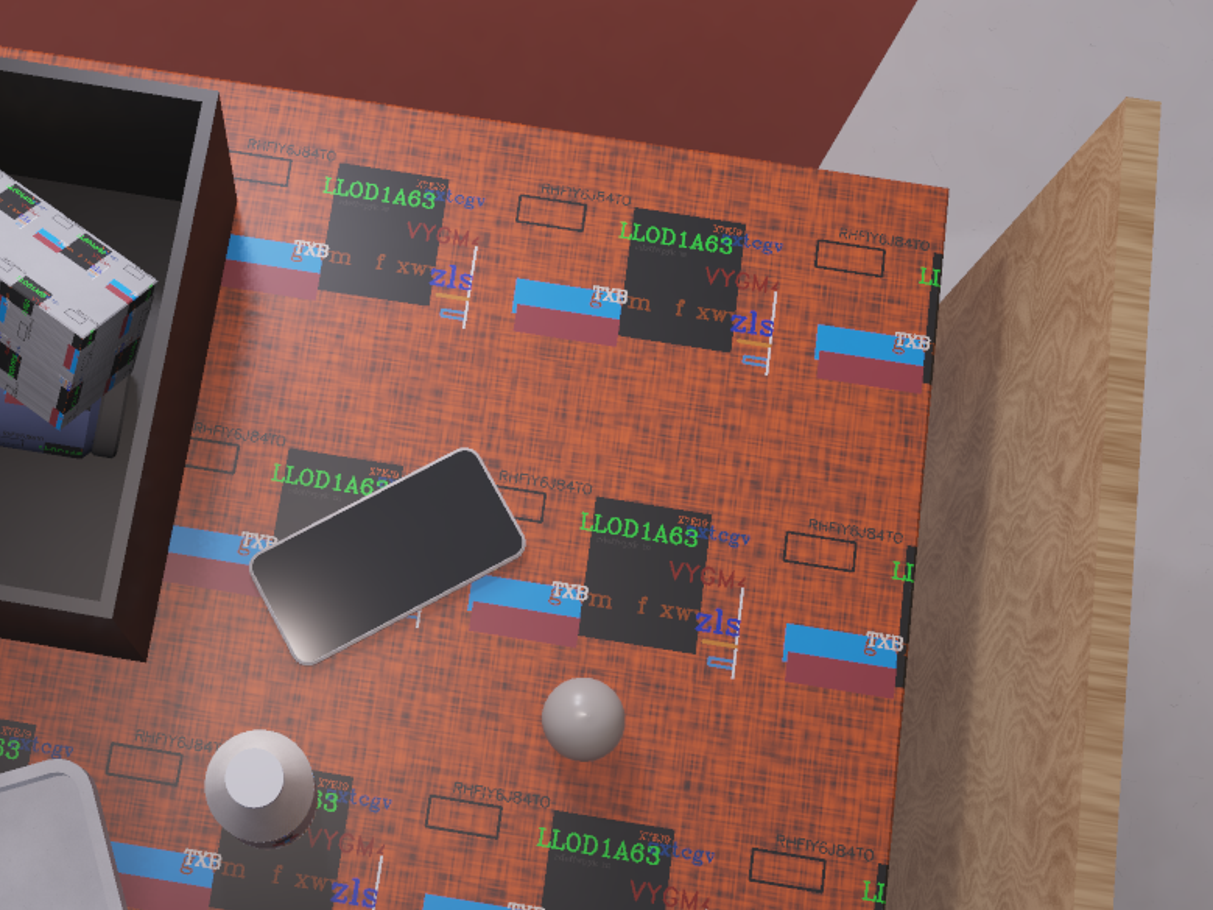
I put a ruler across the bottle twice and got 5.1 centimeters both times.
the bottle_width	5.1 centimeters
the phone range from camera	94.4 centimeters
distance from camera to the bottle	79.9 centimeters
